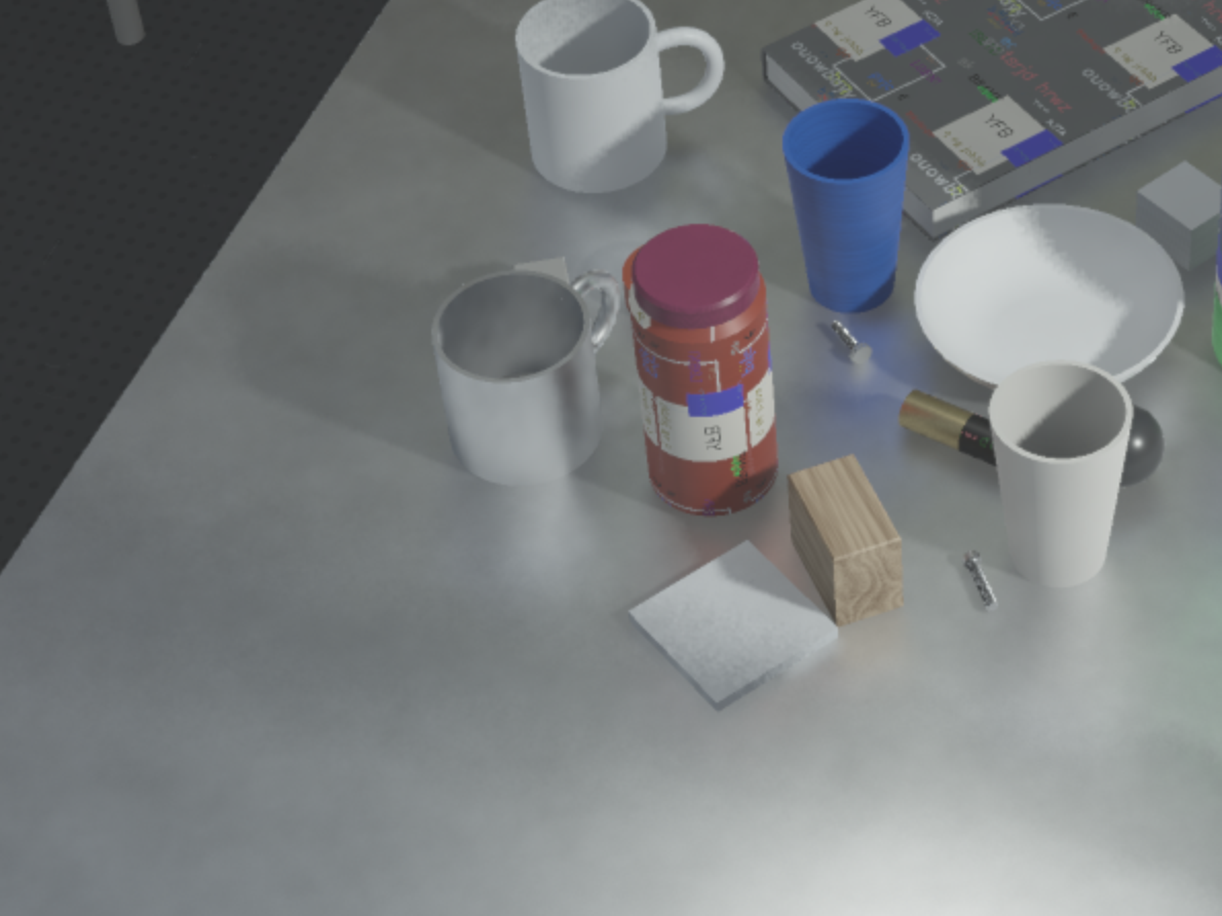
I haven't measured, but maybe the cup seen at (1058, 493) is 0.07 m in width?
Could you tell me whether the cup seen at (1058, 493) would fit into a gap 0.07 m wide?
Yep.

